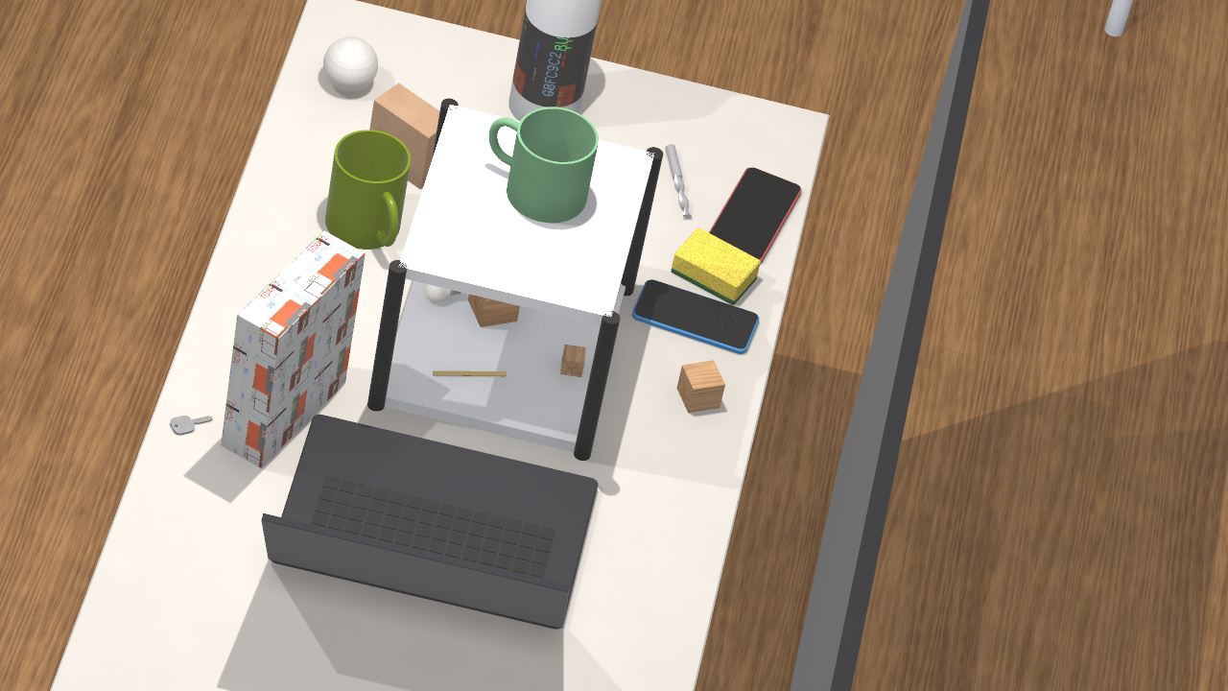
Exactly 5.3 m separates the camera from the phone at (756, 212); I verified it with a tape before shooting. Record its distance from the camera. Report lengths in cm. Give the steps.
Depth = 530.0 cm, as given
So the depth is 530.0 cm.
